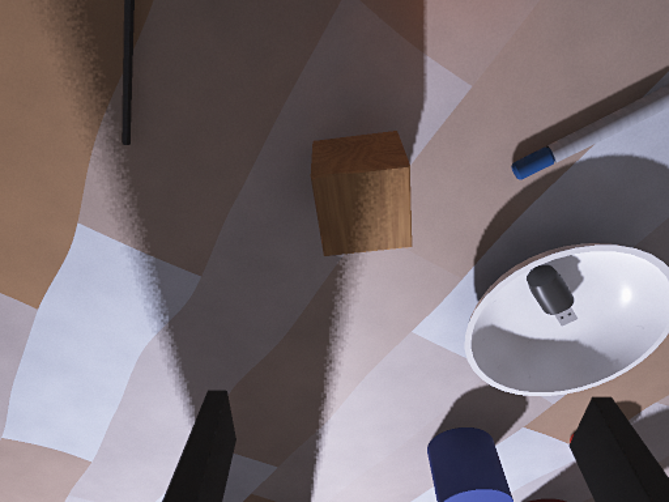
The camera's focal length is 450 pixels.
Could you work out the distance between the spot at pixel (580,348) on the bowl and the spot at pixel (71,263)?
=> 25.4 cm
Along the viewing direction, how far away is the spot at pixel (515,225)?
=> 19.7 cm
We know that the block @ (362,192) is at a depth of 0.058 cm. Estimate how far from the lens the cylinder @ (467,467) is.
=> 26.2 cm
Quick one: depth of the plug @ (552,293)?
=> 19.6 cm
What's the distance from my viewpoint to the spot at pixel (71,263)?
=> 20.5 cm
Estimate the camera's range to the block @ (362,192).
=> It looks closer to 15 cm, so I'd double-check that 0.058 cm.
